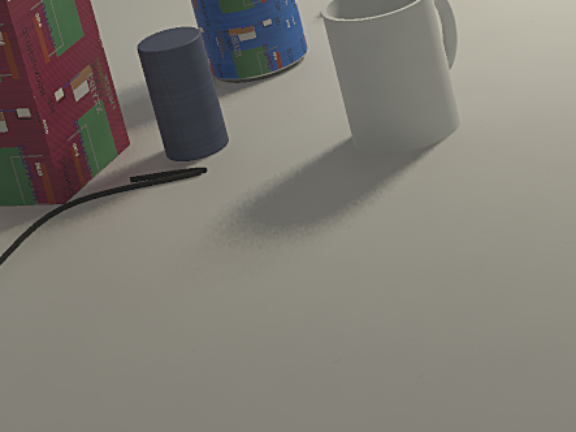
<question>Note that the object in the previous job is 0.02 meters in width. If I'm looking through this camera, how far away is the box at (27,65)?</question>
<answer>Roughly 1.74 meters</answer>
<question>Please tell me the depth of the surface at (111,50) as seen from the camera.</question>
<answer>Roughly 2.05 meters</answer>
